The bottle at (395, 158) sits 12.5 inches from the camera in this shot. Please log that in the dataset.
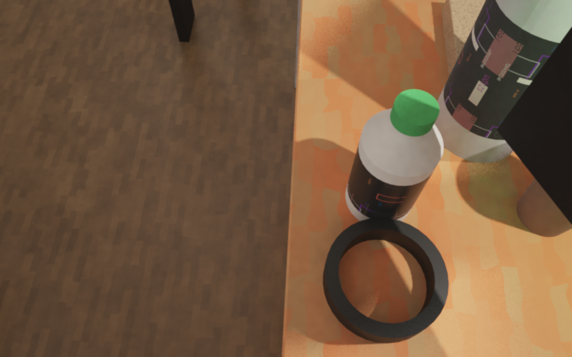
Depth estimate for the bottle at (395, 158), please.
Based on your figure, 12.5 inches.
